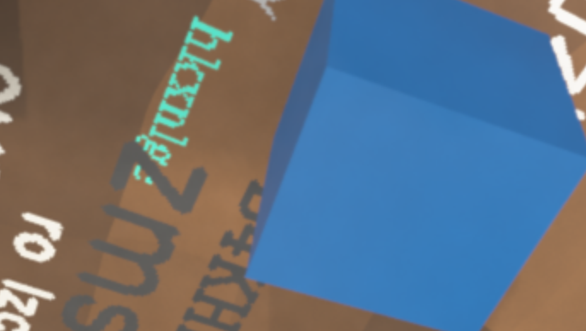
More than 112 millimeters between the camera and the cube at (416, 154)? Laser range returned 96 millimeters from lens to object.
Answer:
nope
